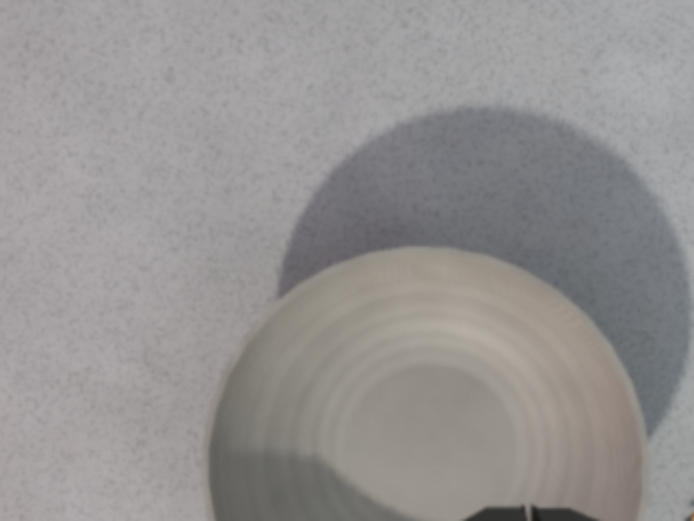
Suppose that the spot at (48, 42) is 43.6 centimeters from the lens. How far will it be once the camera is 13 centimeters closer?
30.6 centimeters
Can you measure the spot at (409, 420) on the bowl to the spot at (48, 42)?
24.5 centimeters
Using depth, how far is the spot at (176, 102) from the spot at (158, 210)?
5.1 centimeters
